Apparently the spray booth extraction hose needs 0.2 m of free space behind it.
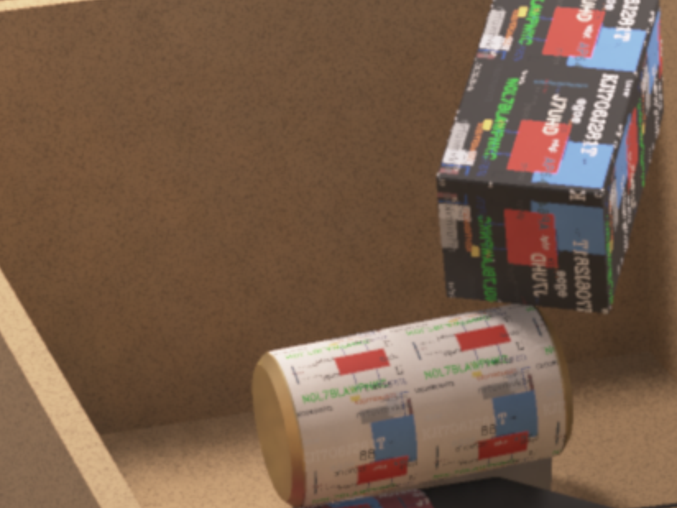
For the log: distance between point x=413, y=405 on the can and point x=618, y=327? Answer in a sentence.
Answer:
It comes to 0.34 m.
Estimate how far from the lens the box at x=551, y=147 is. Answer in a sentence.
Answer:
It's about 1.82 m away.
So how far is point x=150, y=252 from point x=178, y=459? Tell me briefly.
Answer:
Around 0.1 m.
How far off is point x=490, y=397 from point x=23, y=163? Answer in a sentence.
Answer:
I get 0.3 m.
